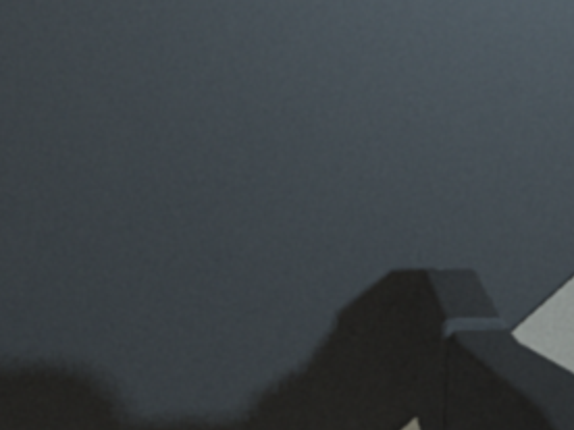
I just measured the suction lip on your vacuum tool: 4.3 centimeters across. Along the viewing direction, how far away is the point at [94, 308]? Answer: around 14.9 centimeters
